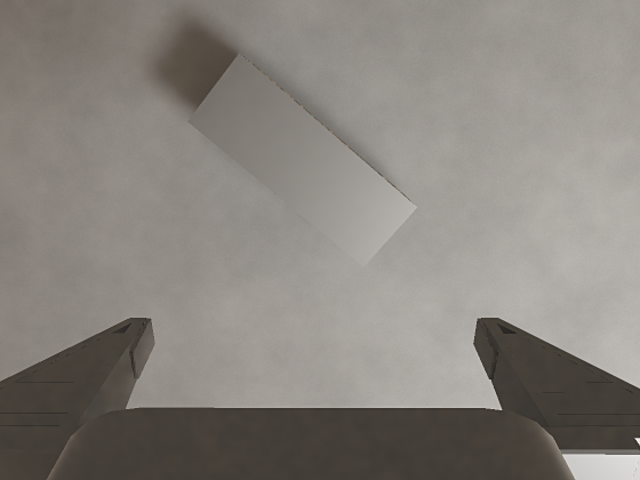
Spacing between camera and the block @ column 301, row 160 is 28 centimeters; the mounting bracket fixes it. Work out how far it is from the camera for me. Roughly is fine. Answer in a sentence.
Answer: The depth is 28 centimeters.
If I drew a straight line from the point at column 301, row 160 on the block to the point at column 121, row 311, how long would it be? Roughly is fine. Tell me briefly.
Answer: 17 centimeters
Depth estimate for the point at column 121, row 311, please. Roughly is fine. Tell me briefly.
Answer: Depth: 36 centimeters.
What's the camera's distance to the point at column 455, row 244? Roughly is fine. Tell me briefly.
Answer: 35 centimeters from the camera.
